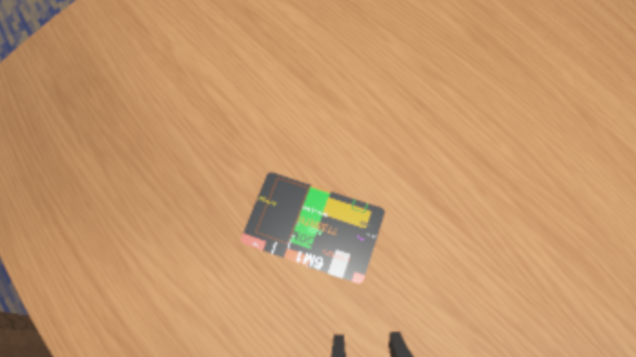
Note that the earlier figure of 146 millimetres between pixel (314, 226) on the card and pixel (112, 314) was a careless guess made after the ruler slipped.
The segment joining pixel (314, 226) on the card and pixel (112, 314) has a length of 156 millimetres.
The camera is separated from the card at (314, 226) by 290 millimetres.
